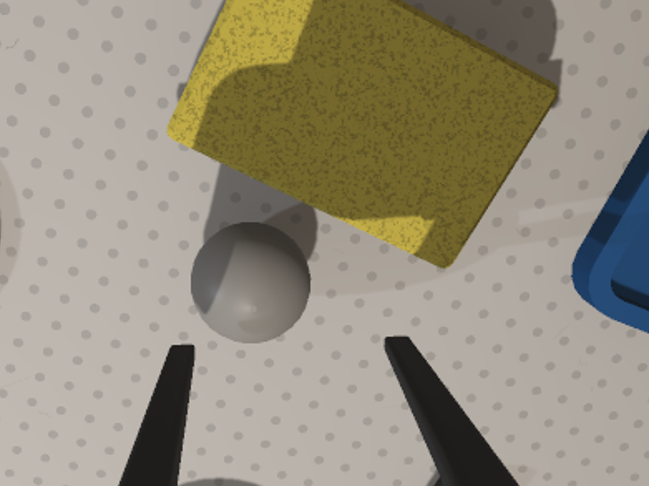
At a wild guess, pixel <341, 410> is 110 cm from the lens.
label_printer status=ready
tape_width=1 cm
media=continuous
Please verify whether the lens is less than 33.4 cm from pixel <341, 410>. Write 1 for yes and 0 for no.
1
